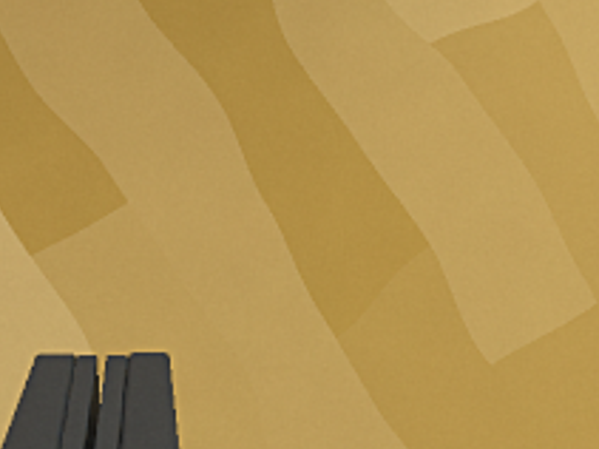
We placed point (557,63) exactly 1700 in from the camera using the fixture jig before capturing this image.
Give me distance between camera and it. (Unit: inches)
About 7.7 in, going by the photo. Is 1700 in a typo?
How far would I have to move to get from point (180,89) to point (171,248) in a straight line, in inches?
0.9 in
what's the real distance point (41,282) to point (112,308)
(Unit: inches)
0.4 in
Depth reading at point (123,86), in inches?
7.3 in
